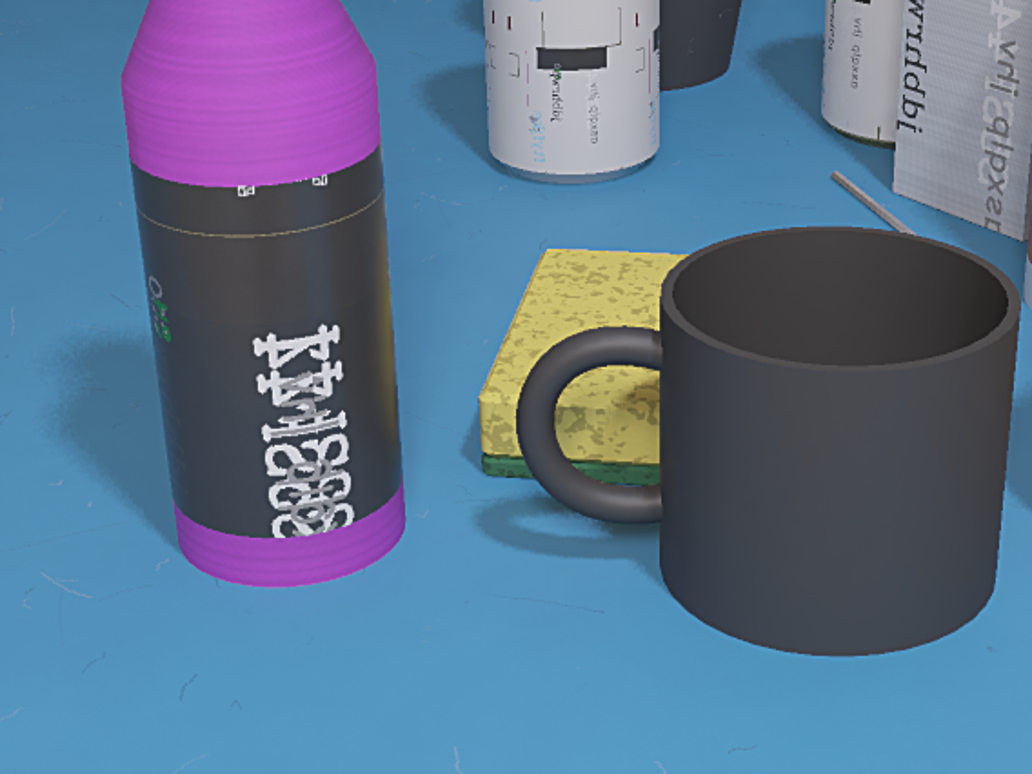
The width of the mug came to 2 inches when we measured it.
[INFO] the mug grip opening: 2 inches.
